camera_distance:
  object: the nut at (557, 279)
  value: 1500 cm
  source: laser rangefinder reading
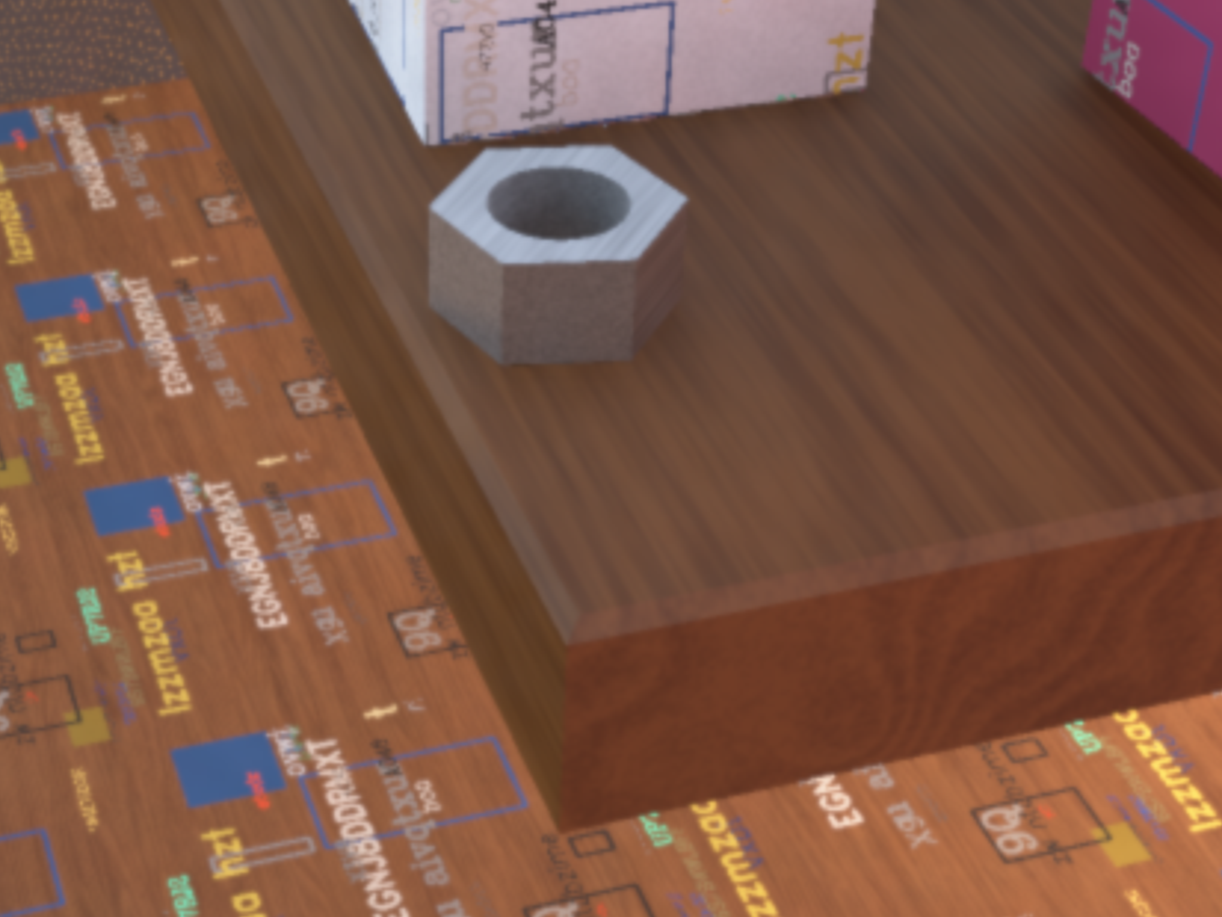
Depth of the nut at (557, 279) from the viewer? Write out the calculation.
1500 cm can't be right, so I'll go by the picture.
Real size: about 2.9 cm
Opposite edges: (430, 255), (682, 255)
Apparent size = 682 - 430 = 252 px
Focal length: about 2600 px
Distance from the camera = focal length * real size / apparent size = 2600 * 2.9 / 252 = 29.9 cm
